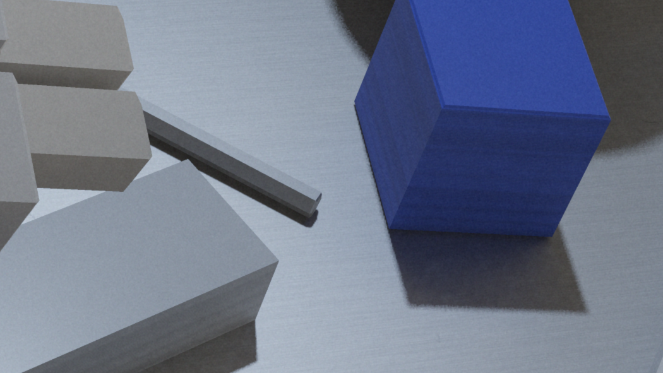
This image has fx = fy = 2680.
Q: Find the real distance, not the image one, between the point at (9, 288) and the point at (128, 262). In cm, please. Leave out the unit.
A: 2.8
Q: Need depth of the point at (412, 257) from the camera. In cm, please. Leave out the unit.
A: 63.1
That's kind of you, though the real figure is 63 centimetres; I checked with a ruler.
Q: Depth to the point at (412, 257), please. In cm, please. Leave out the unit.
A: 63
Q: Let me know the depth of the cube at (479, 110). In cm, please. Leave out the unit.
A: 60.9
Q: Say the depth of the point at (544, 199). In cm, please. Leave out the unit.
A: 63.6
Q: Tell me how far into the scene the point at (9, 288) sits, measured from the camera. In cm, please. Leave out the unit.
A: 56.1
